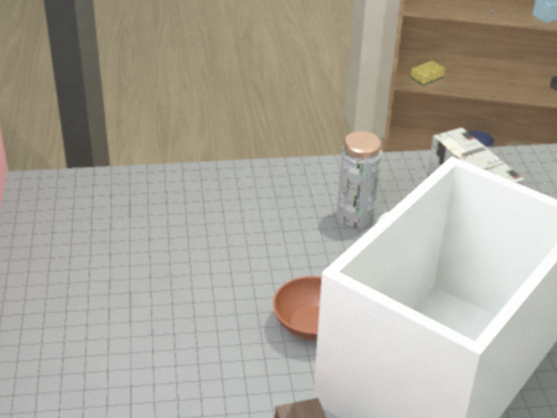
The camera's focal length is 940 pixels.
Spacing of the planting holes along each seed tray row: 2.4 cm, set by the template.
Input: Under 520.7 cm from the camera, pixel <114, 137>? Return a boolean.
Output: true
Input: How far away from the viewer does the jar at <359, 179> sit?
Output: around 141.7 cm
